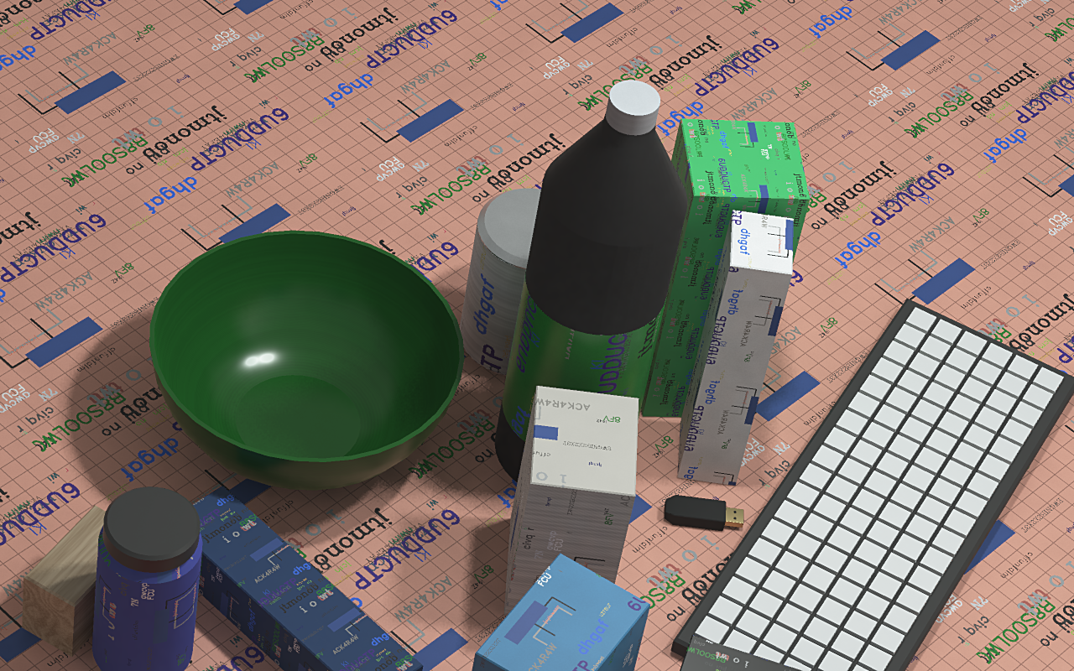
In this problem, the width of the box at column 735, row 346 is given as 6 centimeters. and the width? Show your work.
True size ≈ 6.0 cm (your figure)
Answer: 6.0 cm
